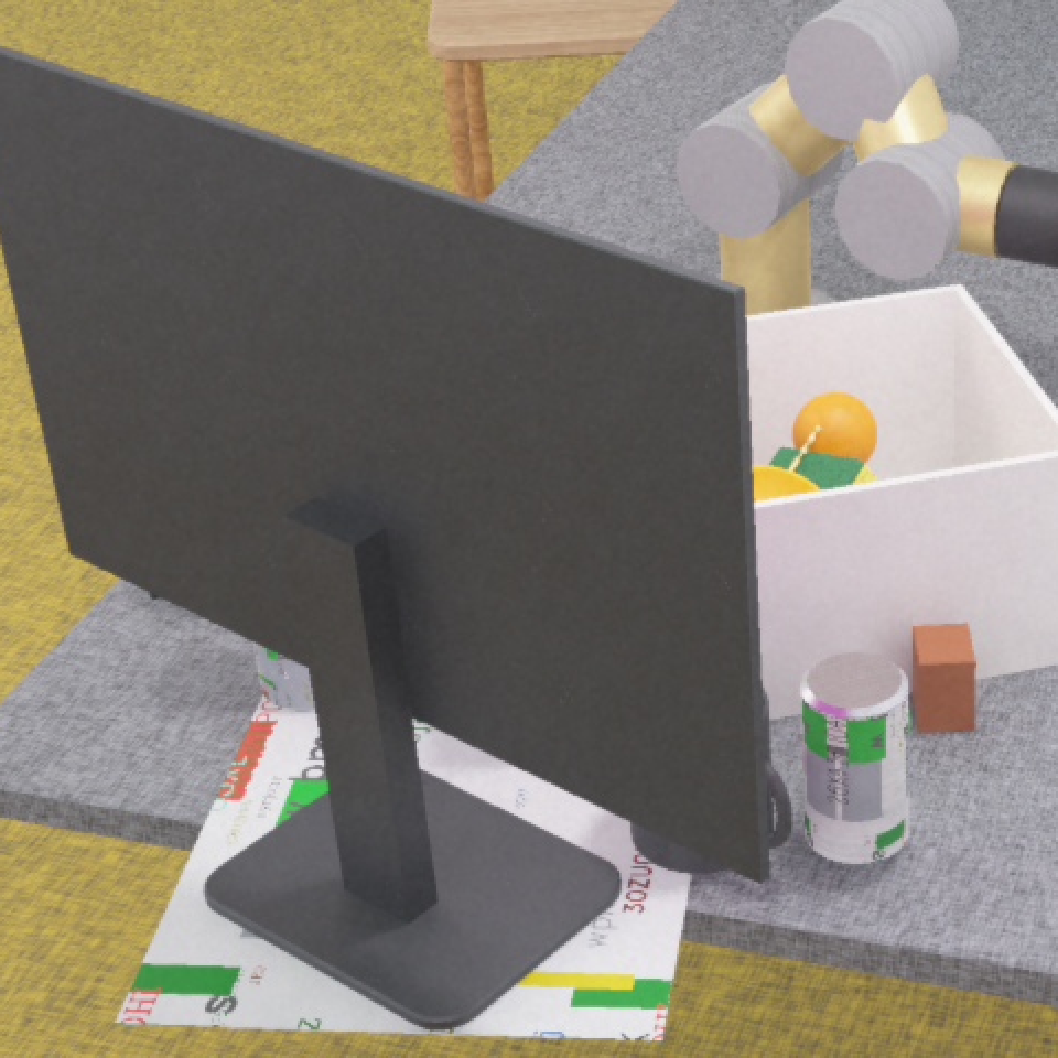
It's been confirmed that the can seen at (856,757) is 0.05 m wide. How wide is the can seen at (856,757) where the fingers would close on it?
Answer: I'll go with the given 0.05 m.
